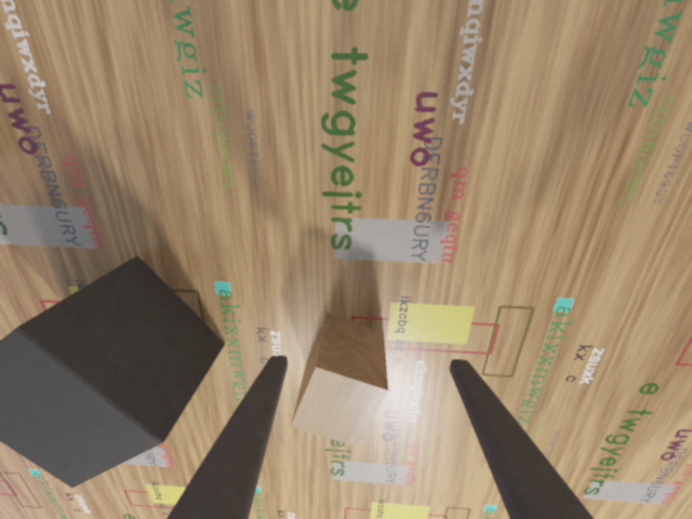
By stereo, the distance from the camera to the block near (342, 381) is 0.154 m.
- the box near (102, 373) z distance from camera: 0.137 m
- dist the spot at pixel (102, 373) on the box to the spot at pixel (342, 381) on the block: 0.107 m
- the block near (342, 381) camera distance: 0.154 m
